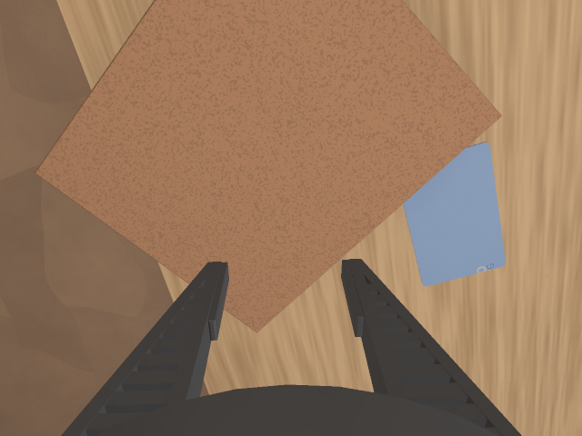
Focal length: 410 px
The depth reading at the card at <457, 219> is 25.1 centimetres.
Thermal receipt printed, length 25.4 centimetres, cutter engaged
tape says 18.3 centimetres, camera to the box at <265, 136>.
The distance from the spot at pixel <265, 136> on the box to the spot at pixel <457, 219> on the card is 13.8 centimetres.
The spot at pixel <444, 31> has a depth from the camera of 20.9 centimetres.
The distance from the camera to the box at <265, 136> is 18.3 centimetres.
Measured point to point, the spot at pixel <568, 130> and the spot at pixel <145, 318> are 29.1 centimetres apart.
